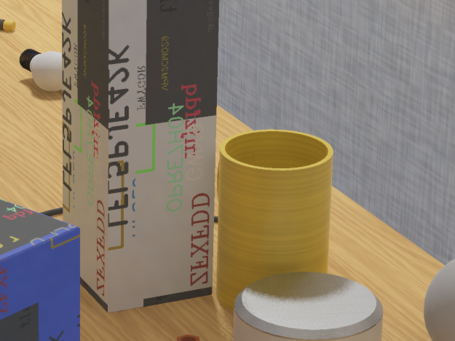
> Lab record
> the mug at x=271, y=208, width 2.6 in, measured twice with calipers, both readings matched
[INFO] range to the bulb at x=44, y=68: 61 in
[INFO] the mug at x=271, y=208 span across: 2.6 in
